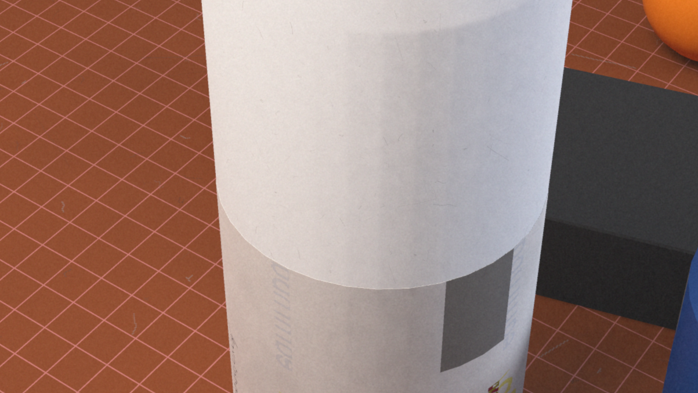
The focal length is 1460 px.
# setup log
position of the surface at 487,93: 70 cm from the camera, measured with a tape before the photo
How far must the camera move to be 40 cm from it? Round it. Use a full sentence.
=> That would be 30 cm.
